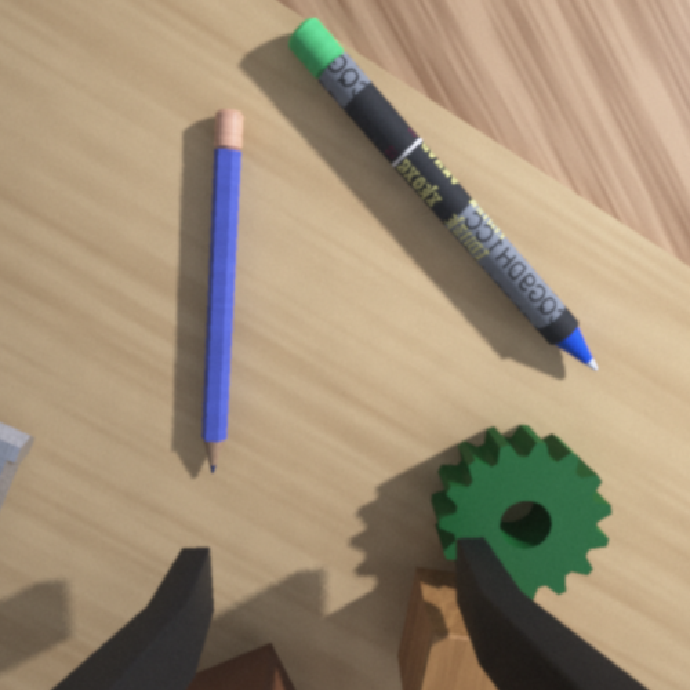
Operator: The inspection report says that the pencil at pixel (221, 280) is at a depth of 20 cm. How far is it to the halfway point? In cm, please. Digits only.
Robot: 10
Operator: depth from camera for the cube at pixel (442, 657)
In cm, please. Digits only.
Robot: 19.4
